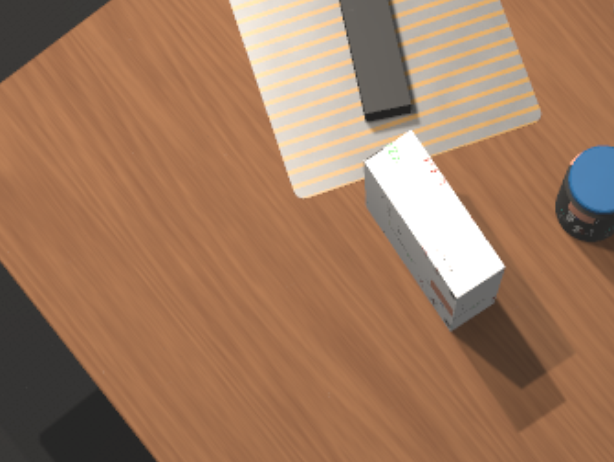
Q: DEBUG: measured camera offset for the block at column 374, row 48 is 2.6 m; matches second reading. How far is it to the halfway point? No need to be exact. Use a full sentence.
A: It works out to 1.3 m.
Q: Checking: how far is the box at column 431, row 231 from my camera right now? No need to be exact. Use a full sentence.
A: The distance between the lens and the box at column 431, row 231 is 2.3 m.
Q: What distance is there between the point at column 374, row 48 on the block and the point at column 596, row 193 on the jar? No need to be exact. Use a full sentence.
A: As the crow flies, the point at column 374, row 48 on the block to the point at column 596, row 193 on the jar is 0.4 m.
